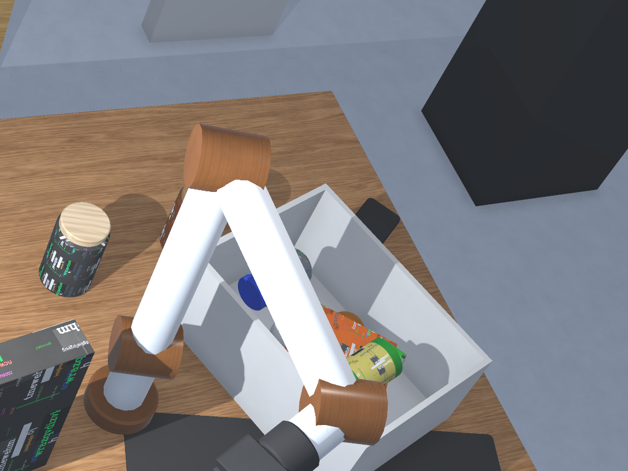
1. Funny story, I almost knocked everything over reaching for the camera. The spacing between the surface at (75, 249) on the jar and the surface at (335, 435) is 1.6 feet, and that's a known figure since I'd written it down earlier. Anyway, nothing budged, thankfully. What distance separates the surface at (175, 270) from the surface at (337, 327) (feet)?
1.2 feet
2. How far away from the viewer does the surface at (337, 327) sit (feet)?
That's 6.5 feet.
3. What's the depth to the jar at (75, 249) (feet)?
6.2 feet.
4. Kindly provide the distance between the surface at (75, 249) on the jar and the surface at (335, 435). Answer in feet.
I'll go with the given 1.6 feet.
